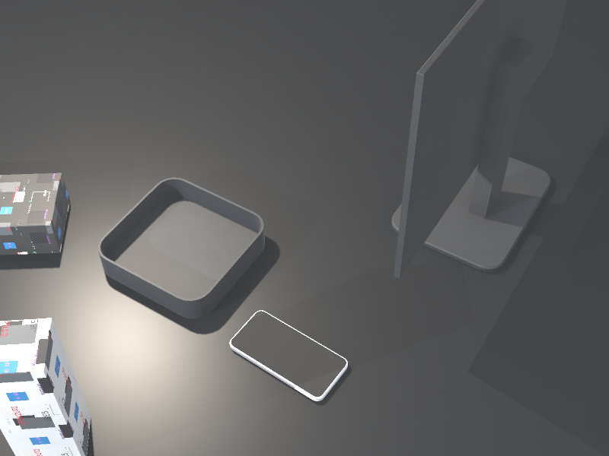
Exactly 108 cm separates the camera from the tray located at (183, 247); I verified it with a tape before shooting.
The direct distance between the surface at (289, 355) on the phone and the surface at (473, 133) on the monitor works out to 32 cm.
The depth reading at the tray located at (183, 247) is 108 cm.
